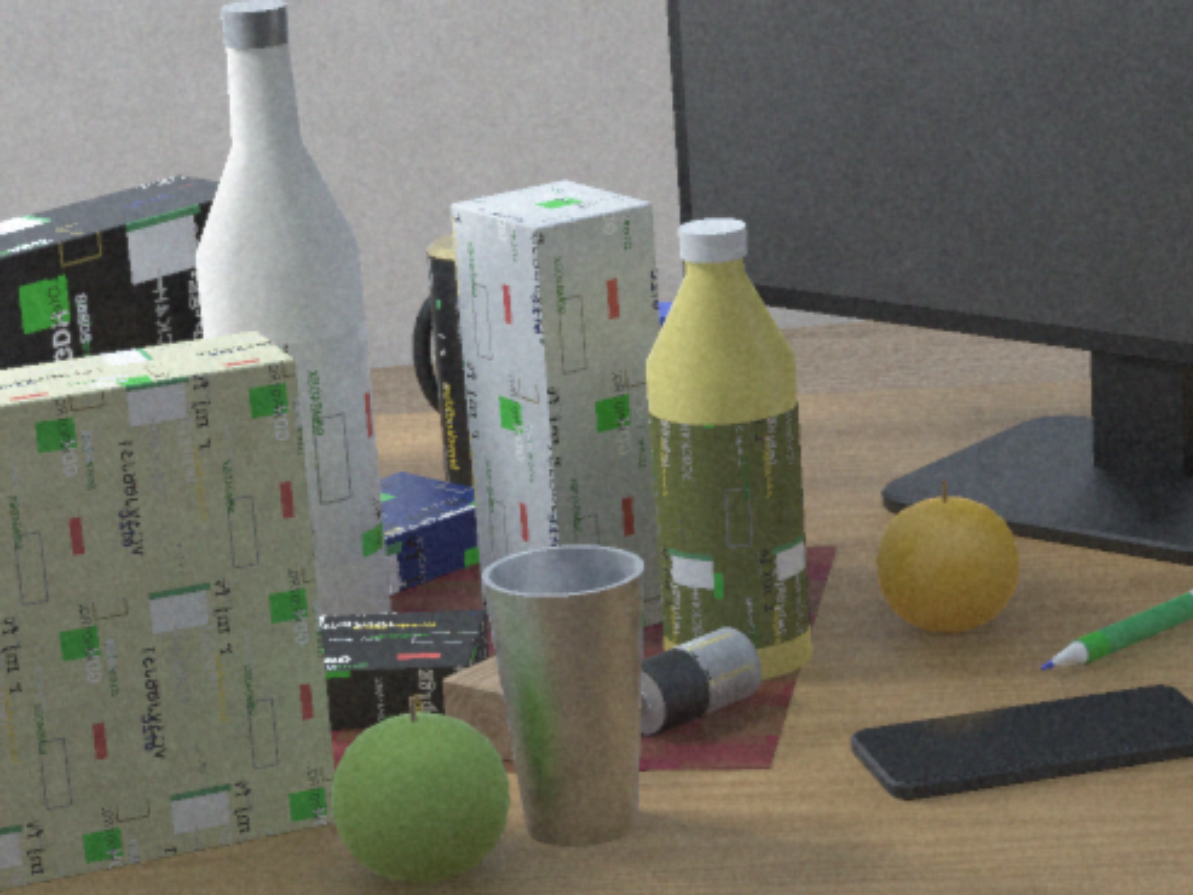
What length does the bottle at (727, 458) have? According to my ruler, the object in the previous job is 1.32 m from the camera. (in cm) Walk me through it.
Depth ~ 185.4 cm
Opposite edges: (712, 218), (736, 627)
Apparent size = sqrt((736 - 712)**2 + (627 - 218)**2) = 410 px
Focal length ~ 4130 px
True size = depth * apparent size / focal length = 185.4 * 410 / 4130 = 18.4 cm
